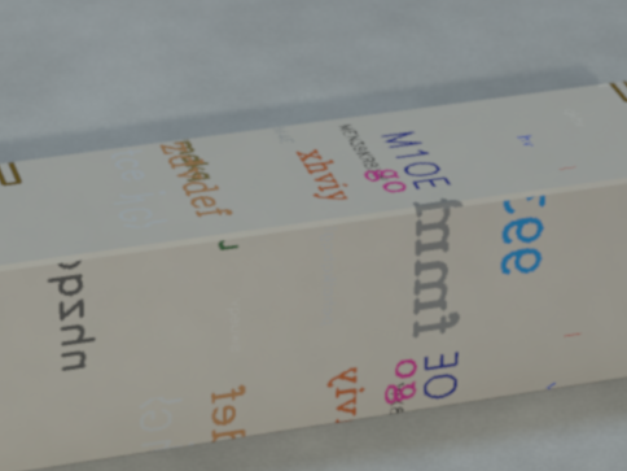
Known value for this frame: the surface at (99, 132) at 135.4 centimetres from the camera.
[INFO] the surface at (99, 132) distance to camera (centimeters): 135.4
